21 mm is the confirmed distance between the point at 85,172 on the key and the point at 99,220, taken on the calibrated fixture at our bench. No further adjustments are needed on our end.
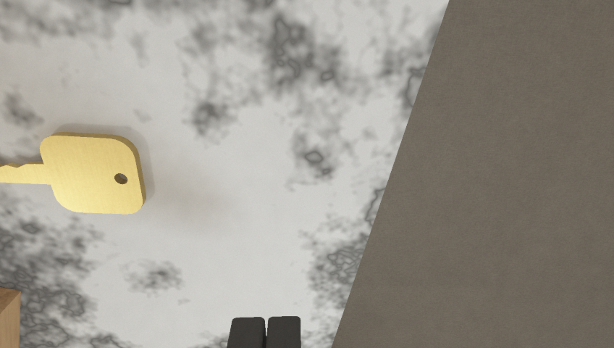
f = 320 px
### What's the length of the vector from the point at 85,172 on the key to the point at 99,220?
Straight-line distance, the point at 85,172 on the key to the point at 99,220: 21 mm.

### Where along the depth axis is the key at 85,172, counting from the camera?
The key at 85,172 is at a depth of 101 mm.

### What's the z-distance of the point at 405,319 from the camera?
The depth of the point at 405,319 is 1603 mm.

